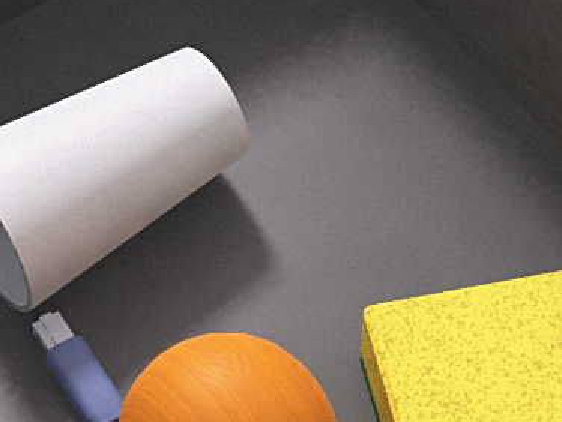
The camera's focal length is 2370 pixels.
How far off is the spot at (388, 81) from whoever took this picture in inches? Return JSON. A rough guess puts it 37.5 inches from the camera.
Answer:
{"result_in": 39.6}
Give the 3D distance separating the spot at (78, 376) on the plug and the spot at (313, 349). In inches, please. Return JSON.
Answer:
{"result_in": 3.7}
